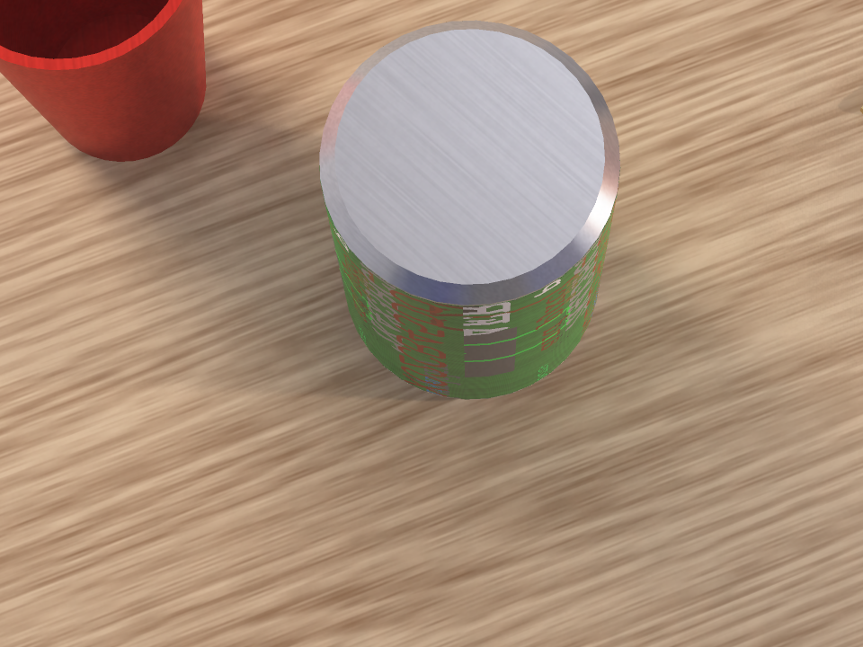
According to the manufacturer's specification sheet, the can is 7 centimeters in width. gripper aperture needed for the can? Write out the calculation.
Actual span ≈ 7.0 cm (given)
No estimate is needed, so the answer is 7.0 cm.
